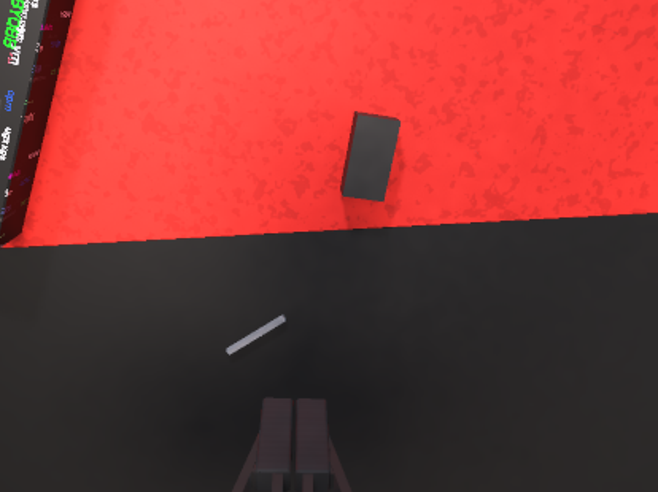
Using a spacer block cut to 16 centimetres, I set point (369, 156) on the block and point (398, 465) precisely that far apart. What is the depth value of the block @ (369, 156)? approx. 18.7 centimetres
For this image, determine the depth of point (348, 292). approx. 21.9 centimetres
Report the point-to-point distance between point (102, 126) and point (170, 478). approx. 17.2 centimetres
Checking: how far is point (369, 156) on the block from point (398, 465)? 16 centimetres
